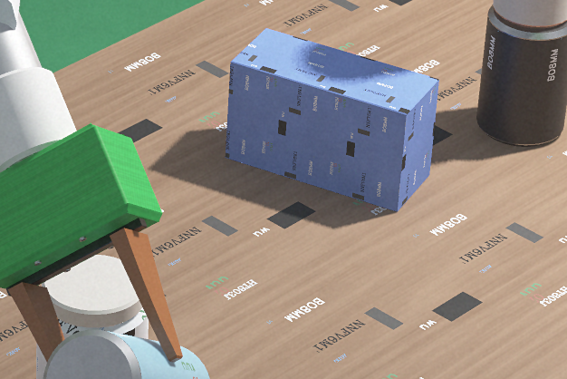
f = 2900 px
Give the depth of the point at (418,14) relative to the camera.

2.63 meters

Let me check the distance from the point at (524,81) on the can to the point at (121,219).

0.67 meters

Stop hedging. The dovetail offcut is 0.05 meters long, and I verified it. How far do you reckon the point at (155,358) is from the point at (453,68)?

0.82 meters

